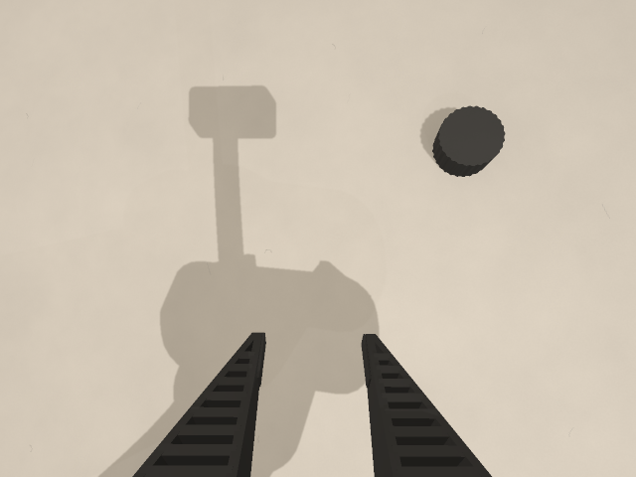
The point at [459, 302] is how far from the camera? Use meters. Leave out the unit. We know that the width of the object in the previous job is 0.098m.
0.192
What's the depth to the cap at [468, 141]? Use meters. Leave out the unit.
0.182
